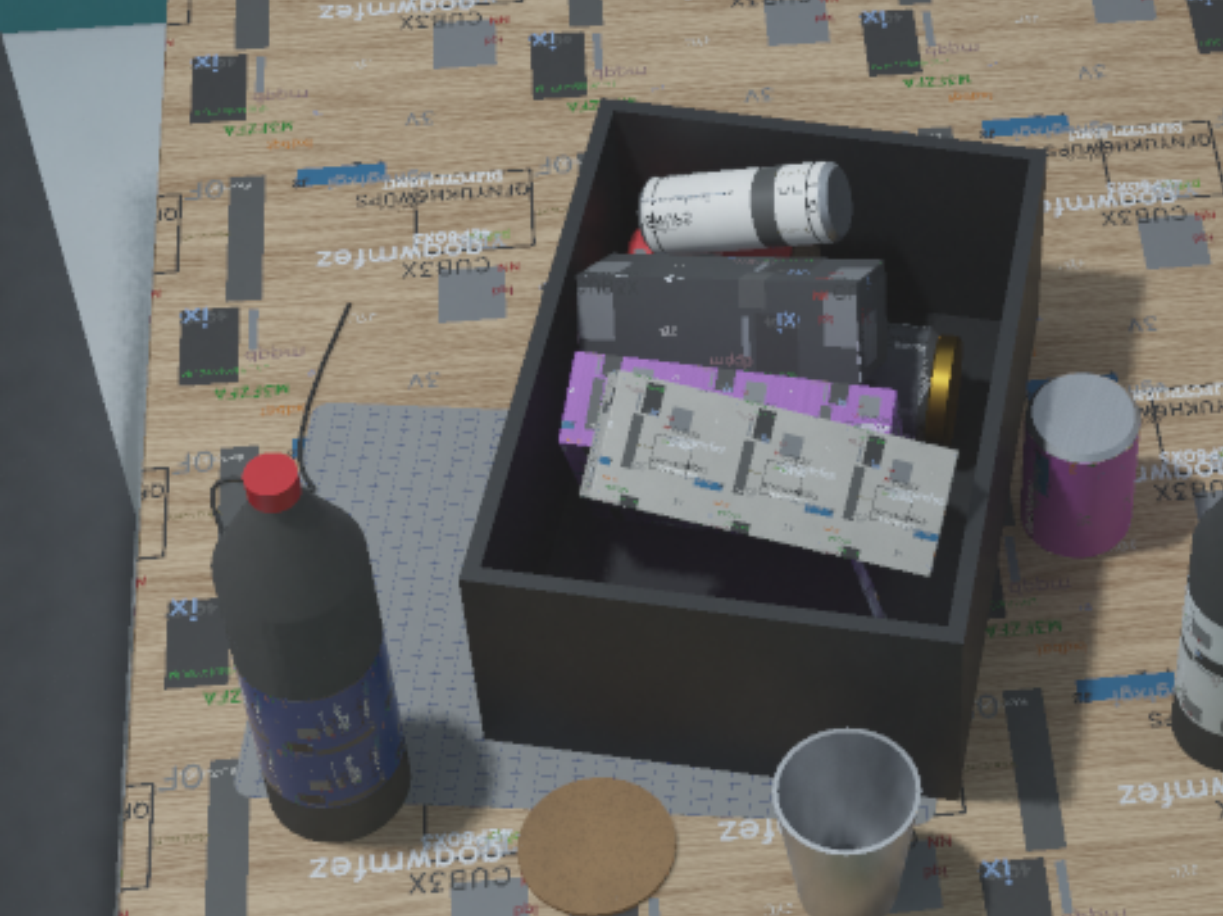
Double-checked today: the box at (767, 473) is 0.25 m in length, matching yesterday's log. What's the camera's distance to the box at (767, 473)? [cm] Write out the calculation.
True span ≈ 25.0 cm (given)
Endpoints: (596, 432), (941, 512)
Span in the image = √((941 − 596)² + (512 − 432)²) = 354 px
Focal length ≈ 3320 px
Depth = focal length × true span / span in the image = 3320 × 25.0 / 354 = 234.5 cm
